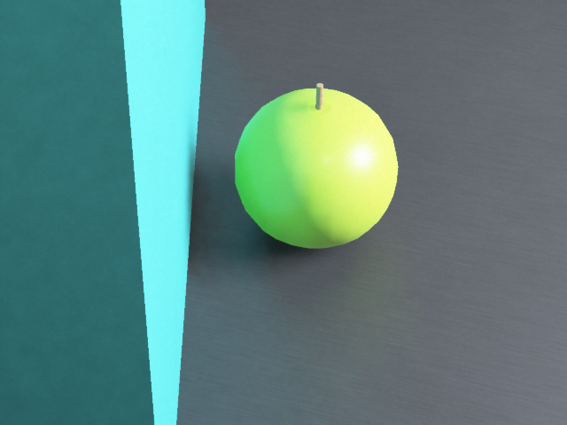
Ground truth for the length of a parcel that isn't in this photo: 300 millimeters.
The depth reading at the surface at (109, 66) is 236 millimeters.
